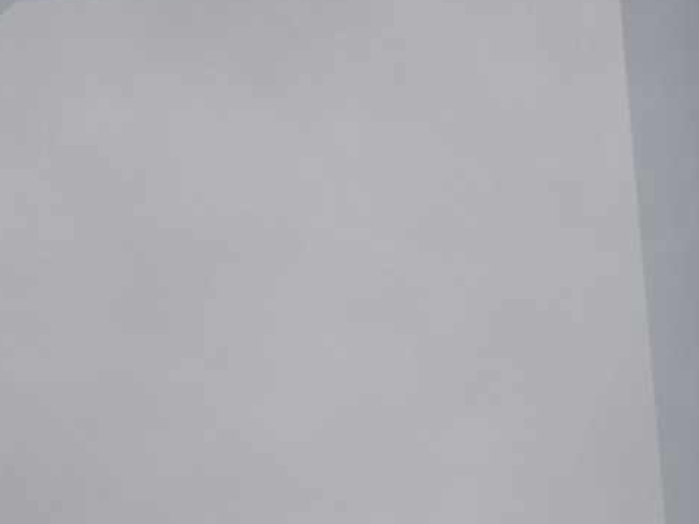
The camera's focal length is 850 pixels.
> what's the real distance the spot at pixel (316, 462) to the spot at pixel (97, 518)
roughly 4.4 centimetres
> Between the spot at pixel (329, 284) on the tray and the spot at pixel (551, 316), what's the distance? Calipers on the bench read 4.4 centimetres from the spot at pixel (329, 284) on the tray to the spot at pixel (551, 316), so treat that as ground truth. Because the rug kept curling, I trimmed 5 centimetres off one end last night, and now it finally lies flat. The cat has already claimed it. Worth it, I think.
4.4 centimetres
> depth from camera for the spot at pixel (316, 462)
roughly 16.6 centimetres
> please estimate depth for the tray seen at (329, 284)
roughly 16.5 centimetres
